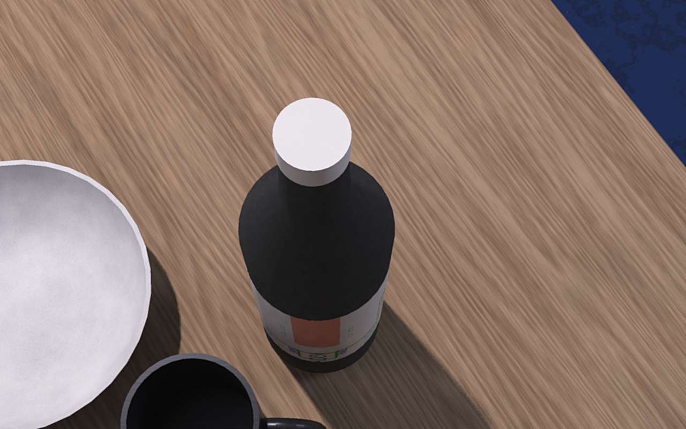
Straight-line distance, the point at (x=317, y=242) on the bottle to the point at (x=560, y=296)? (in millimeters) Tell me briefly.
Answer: It comes to 277 millimetres.
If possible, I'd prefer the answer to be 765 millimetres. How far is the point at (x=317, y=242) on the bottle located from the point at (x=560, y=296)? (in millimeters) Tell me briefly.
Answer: Around 277 millimetres, point to point.
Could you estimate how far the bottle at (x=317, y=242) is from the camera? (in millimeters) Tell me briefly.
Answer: 462 millimetres or so.
